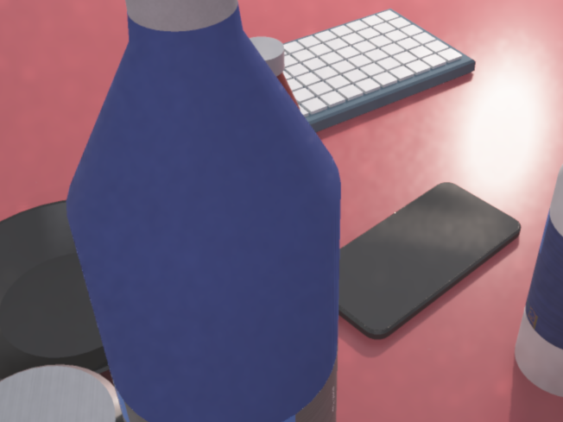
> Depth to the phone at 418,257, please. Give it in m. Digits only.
0.548
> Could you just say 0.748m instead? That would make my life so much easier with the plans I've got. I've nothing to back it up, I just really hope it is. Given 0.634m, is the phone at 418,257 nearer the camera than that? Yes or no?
Yes.
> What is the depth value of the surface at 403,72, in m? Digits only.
0.718
